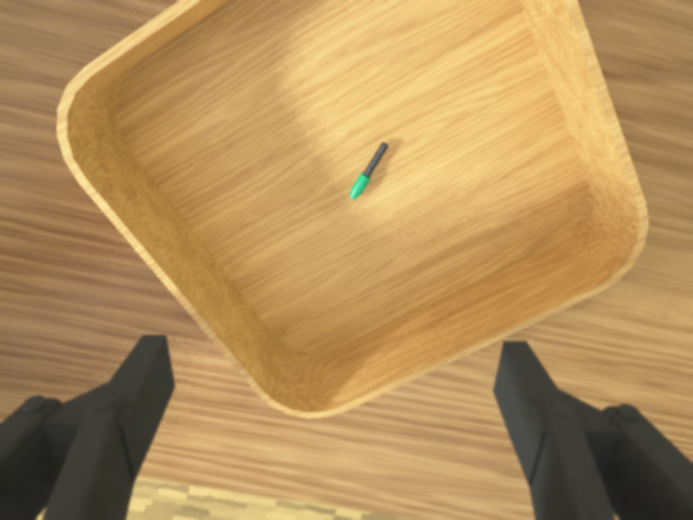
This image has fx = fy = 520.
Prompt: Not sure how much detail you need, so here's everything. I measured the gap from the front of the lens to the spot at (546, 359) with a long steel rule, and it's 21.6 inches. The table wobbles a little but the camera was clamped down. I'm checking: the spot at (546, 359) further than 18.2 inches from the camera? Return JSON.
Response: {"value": true}

